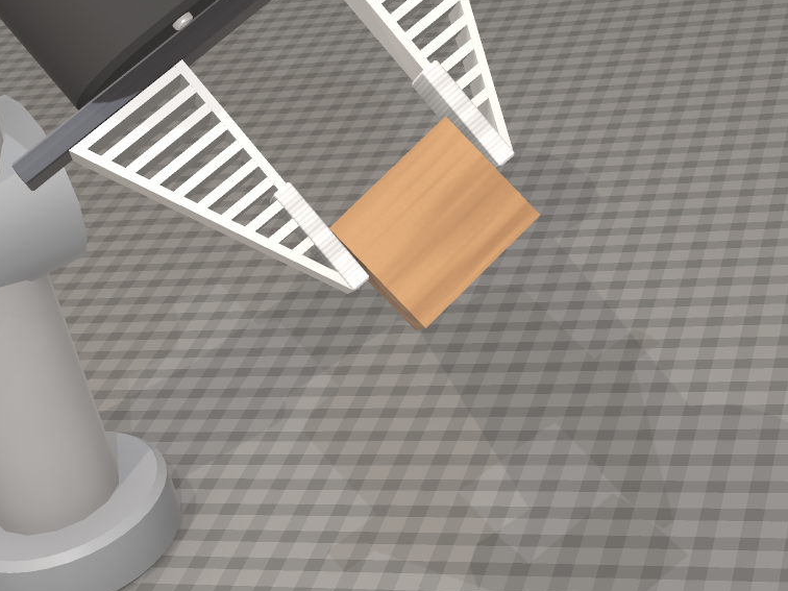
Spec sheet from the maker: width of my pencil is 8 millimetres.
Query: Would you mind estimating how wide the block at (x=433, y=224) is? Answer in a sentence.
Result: My estimate is 41 millimetres.
